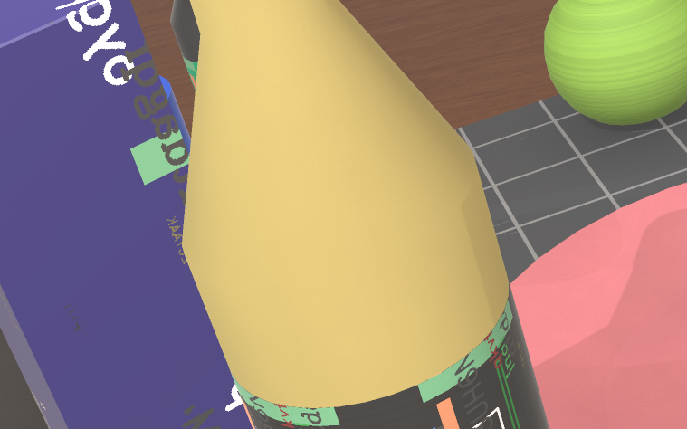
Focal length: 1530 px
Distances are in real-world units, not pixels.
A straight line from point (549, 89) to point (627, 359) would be 212.5 cm long.
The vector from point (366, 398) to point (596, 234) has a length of 30.8 cm.
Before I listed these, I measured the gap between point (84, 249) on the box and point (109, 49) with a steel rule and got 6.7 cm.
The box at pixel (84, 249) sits 50.8 cm from the camera.
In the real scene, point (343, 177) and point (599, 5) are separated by 40.8 cm, point to point.
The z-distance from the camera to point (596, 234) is 65.7 cm.
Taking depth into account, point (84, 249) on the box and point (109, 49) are 6.7 cm apart.
